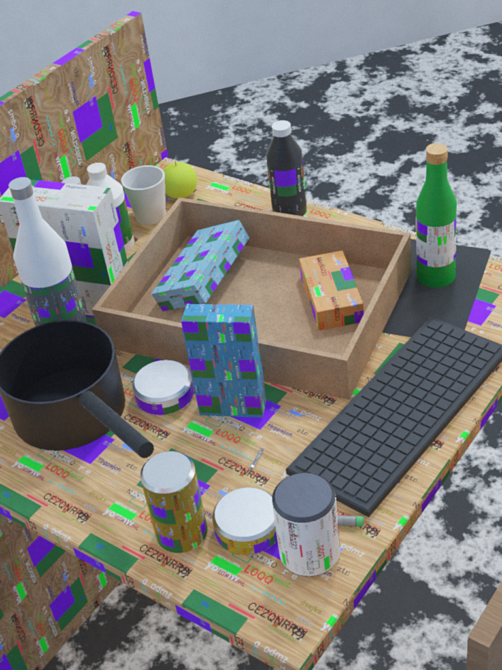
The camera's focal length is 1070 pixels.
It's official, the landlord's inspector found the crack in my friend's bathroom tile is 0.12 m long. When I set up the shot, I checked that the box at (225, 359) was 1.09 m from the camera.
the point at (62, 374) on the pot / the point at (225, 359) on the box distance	0.23 m.
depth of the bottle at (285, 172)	1.35 m.
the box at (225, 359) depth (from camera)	1.09 m.
